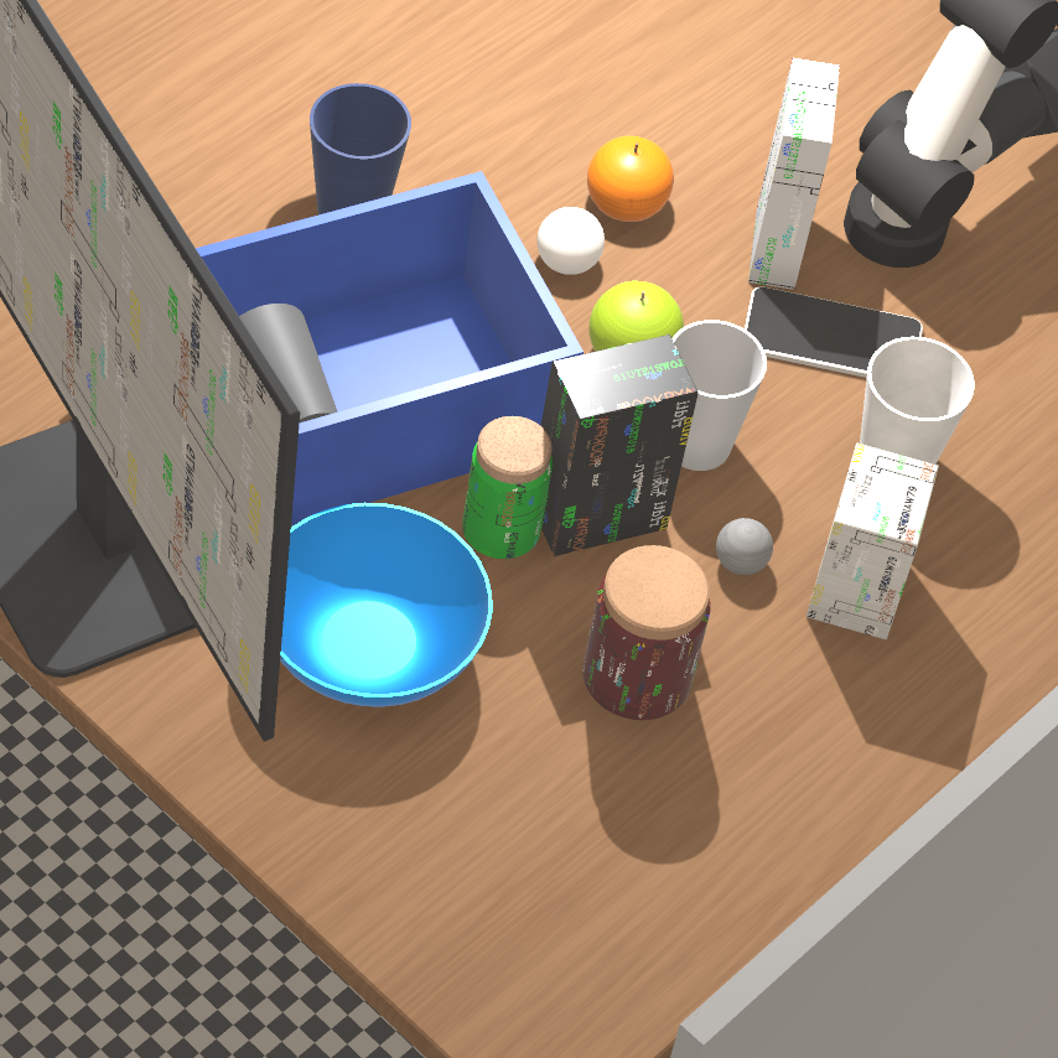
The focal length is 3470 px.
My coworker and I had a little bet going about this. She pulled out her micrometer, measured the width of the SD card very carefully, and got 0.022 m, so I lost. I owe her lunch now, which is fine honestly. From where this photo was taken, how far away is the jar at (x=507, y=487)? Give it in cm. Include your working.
Physical size ≈ 6.1 cm
Edges: (468, 481), (546, 493)
Size in the image = √((546 - 468)² + (493 - 481)²) = 79 px
Distance = focal length × physical size / size in the image = 3470 × 6.1 / 79 = 267.9 cm
